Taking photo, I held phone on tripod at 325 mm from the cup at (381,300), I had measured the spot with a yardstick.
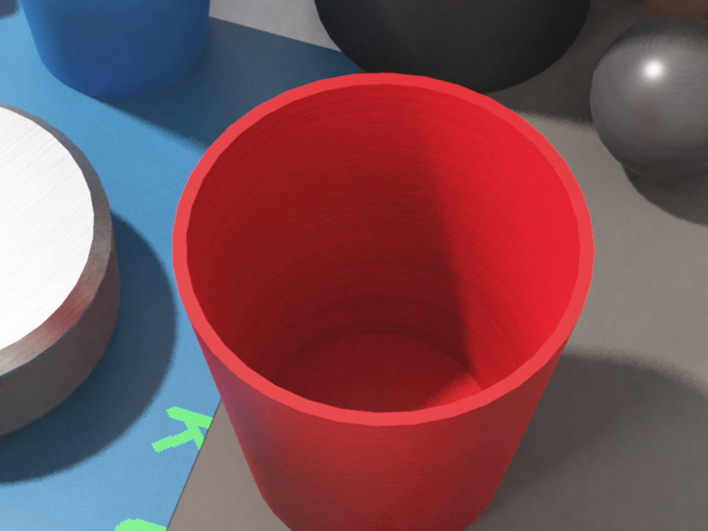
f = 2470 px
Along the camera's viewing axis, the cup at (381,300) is 325 mm out.
